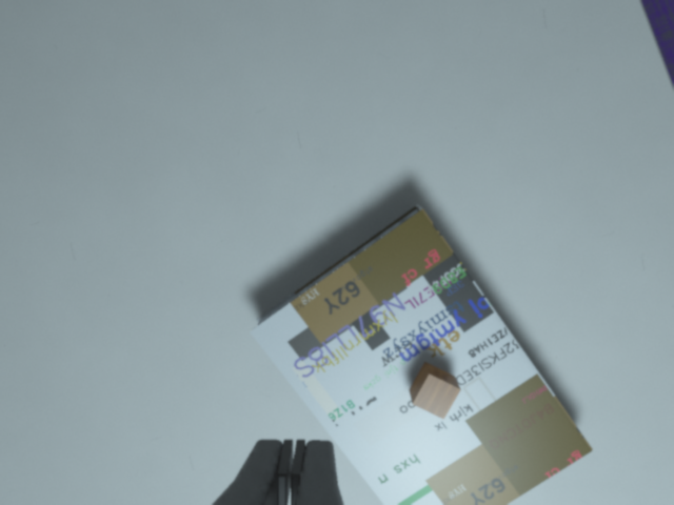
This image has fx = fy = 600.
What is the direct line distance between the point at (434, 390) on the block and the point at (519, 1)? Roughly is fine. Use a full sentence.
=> A straight line from the point at (434, 390) on the block to the point at (519, 1) would be 24 centimeters long.
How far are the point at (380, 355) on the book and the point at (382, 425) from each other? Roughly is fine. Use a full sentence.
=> The distance from the point at (380, 355) on the book to the point at (382, 425) is 5 centimeters.
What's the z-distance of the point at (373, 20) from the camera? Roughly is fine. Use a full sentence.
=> The distance between the lens and the point at (373, 20) is 36 centimeters.
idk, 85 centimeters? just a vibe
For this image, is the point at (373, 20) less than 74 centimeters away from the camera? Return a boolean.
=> true
